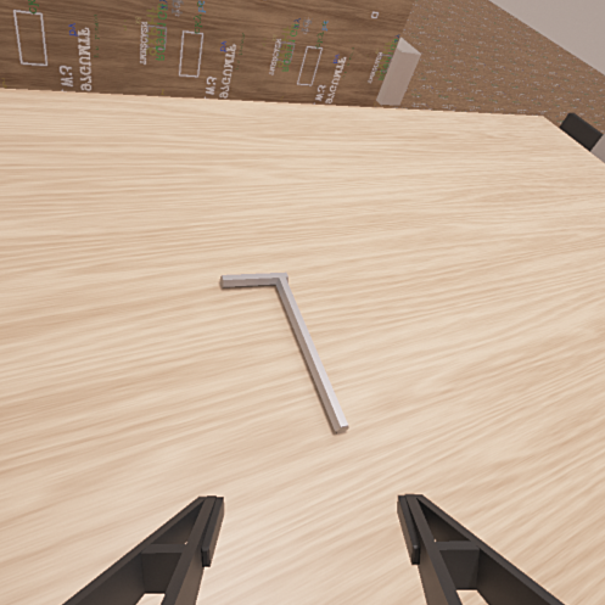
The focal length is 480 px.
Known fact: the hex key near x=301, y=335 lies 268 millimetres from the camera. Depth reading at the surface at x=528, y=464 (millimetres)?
The depth is 257 millimetres.
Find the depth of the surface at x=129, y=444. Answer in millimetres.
That's 208 millimetres.
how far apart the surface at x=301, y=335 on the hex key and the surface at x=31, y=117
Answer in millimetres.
Straight line: 253 millimetres.
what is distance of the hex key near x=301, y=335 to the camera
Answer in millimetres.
268 millimetres from the camera.
